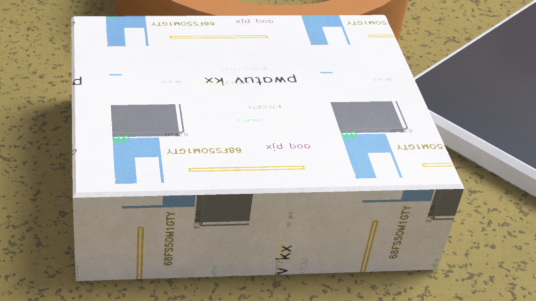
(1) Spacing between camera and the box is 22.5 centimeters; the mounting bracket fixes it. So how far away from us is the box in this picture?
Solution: 22.5 centimeters
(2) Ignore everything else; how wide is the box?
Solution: approximately 8.8 centimeters
